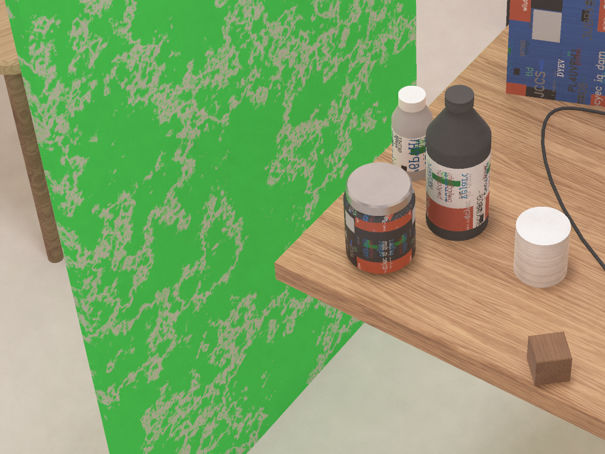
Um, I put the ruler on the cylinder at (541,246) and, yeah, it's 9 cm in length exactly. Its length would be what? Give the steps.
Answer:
True size ≈ 9.0 cm (from the question)
Answer: 9.0 cm
